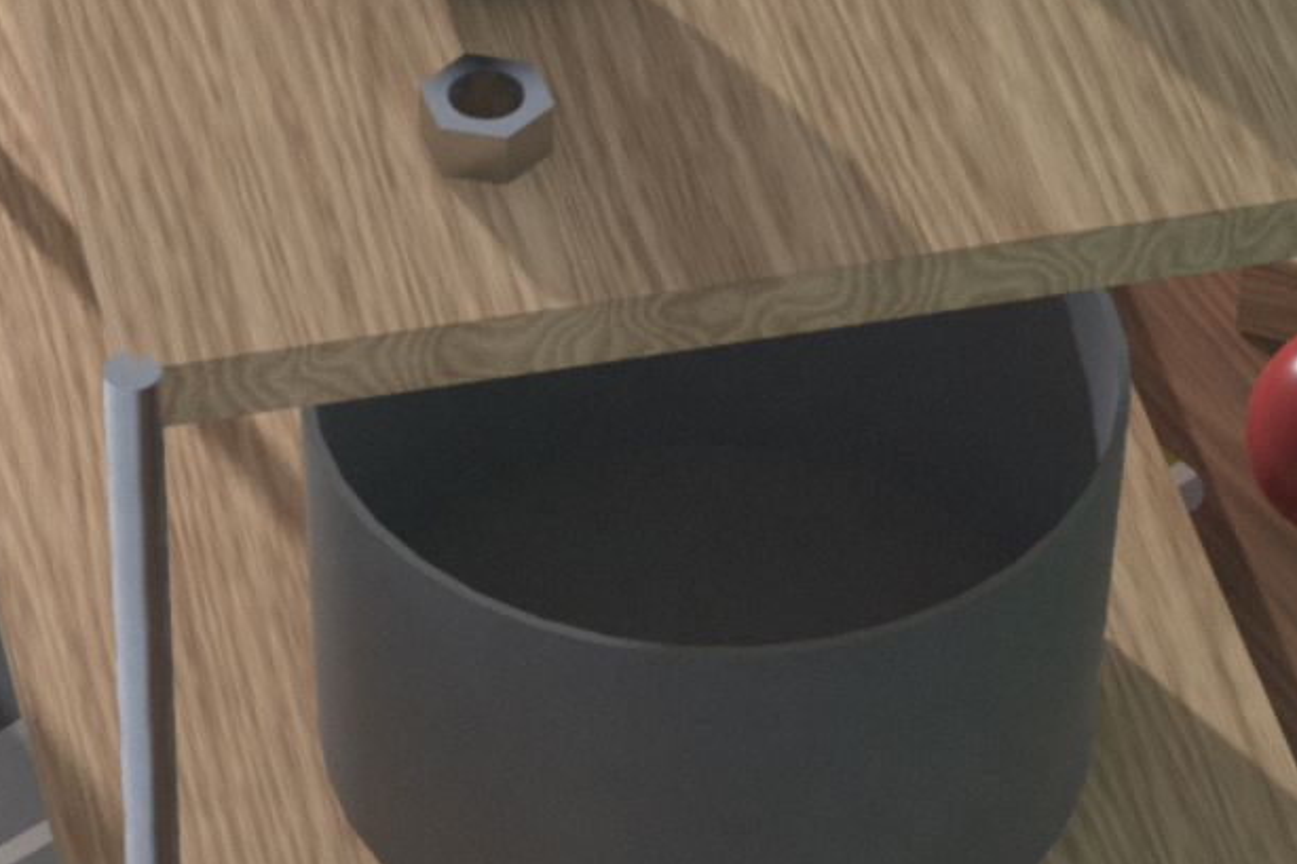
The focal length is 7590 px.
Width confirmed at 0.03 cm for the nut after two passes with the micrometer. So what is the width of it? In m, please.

It looks closer to 0.03 m, so I'd double-check that 0.03 cm.

